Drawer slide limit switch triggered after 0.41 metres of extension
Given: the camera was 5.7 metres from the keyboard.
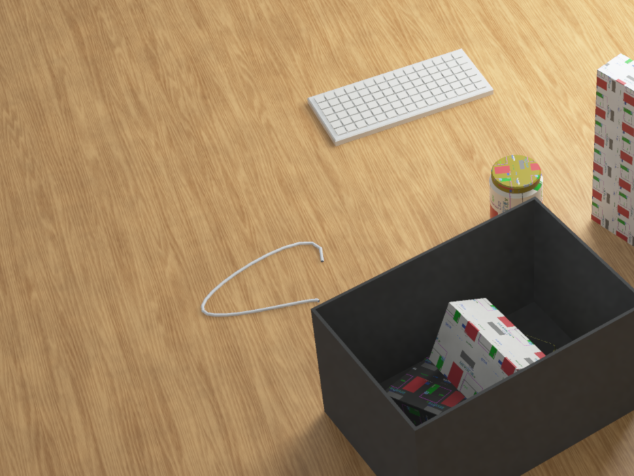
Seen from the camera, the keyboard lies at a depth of 5.7 metres.
